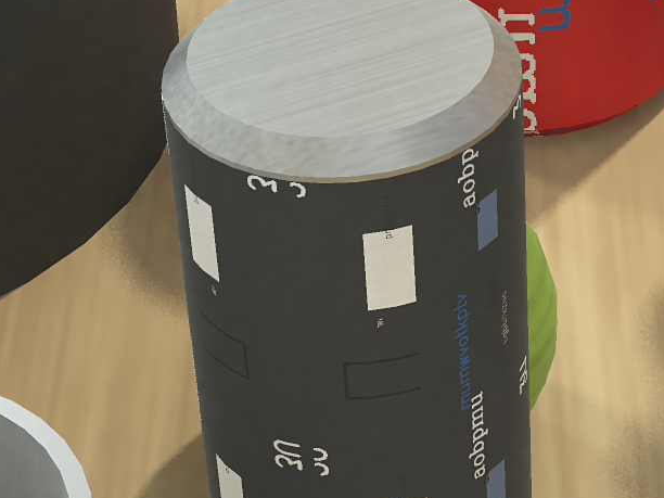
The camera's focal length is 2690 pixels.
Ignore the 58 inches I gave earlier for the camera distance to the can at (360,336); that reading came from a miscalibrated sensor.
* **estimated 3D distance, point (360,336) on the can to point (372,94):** 1.4 inches
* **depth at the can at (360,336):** 15.4 inches
